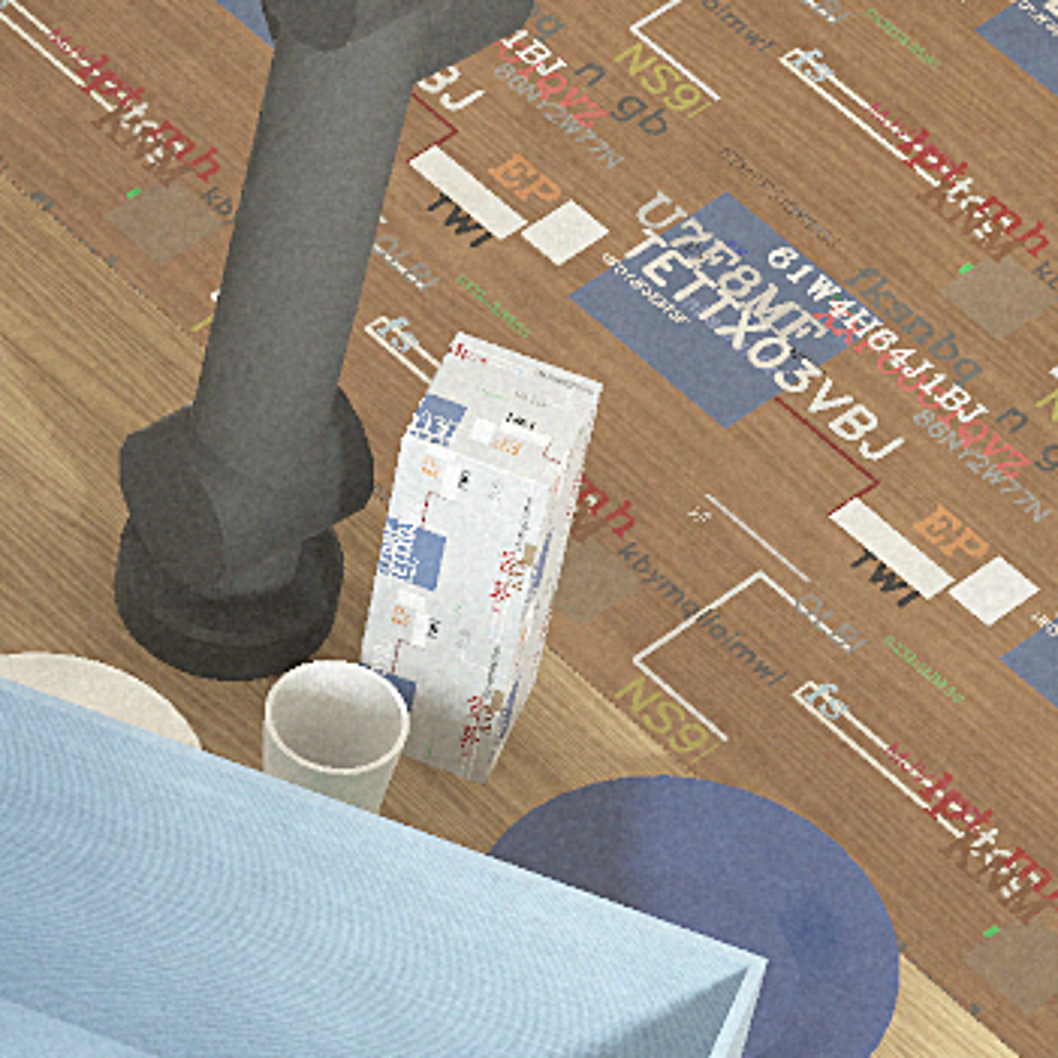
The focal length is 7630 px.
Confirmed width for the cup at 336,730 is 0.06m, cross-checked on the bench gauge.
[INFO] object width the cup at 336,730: 0.06m
